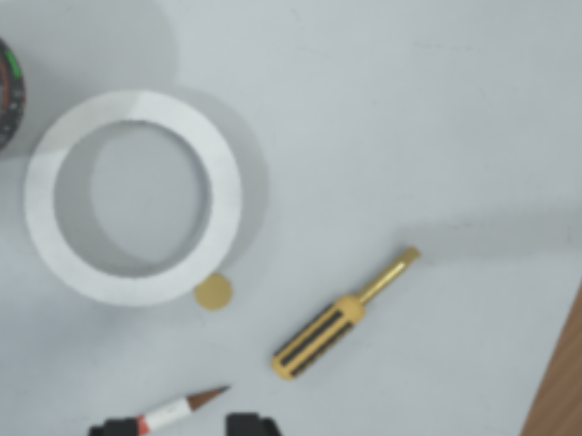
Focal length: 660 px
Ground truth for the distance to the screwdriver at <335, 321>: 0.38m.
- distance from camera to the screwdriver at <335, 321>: 0.38m
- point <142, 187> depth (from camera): 0.36m
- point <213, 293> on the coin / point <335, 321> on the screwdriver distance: 0.07m
